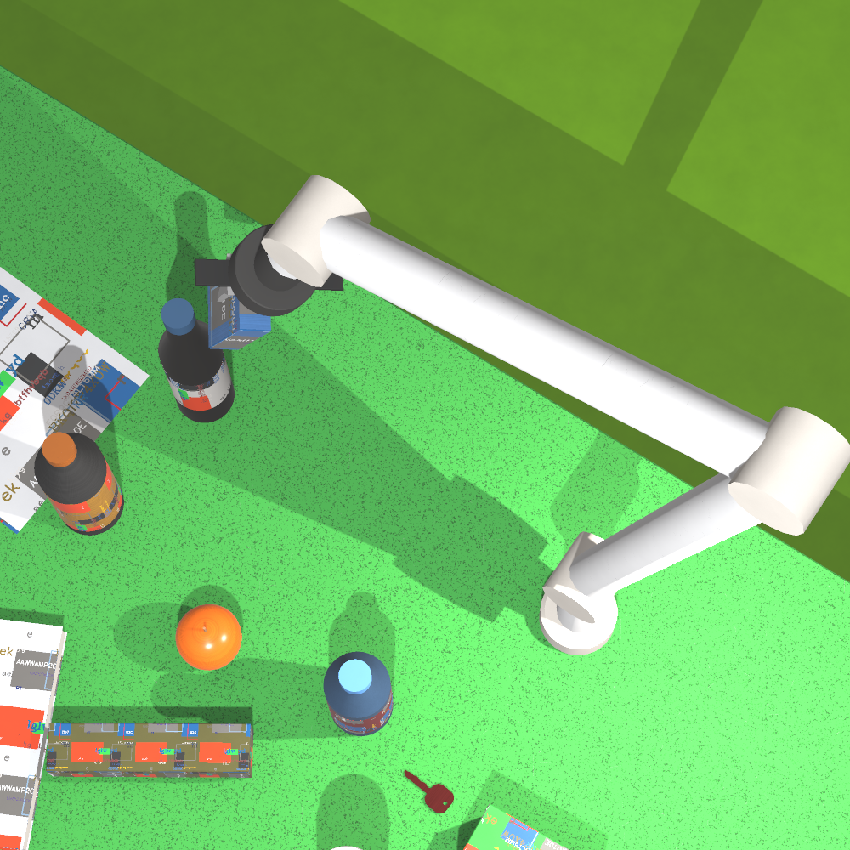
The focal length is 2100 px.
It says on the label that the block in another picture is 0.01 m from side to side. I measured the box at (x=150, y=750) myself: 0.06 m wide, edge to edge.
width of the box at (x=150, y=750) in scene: 0.06 m
